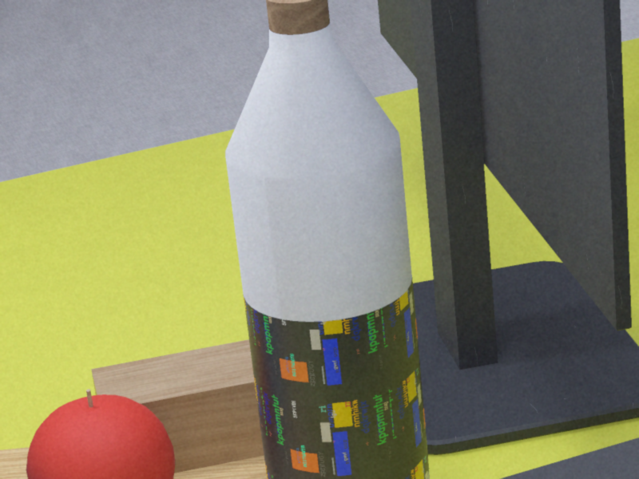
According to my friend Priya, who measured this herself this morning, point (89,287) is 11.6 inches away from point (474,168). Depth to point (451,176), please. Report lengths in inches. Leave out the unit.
35.8
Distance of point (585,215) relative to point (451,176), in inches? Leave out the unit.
6.2
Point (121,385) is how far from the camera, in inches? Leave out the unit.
35.4
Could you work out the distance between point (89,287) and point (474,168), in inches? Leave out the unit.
11.6
